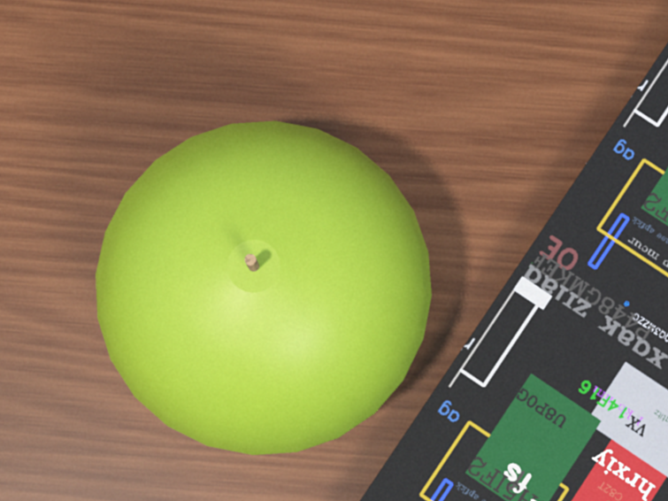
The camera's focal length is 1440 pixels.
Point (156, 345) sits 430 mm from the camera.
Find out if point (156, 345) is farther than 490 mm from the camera no
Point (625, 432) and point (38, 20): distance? about 260 mm
